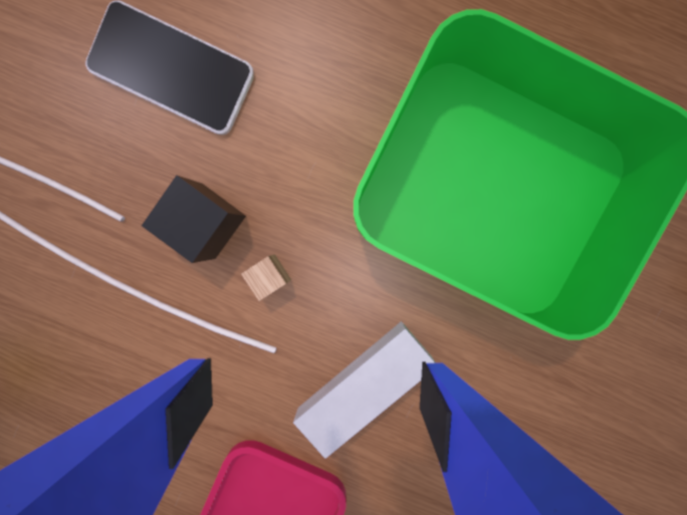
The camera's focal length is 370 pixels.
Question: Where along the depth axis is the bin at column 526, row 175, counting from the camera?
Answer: 0.33 metres

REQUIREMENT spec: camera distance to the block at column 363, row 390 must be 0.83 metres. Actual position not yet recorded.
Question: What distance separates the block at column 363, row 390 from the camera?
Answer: 0.322 metres

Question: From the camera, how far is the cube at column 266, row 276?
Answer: 0.319 metres

